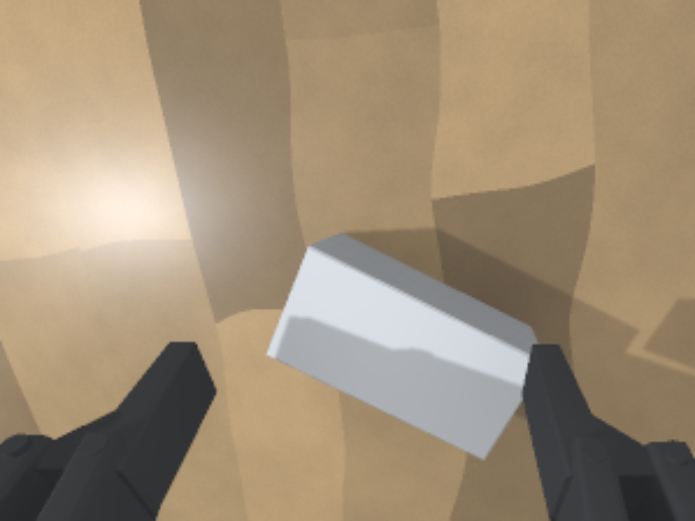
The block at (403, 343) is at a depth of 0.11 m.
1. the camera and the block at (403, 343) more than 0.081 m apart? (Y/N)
Y
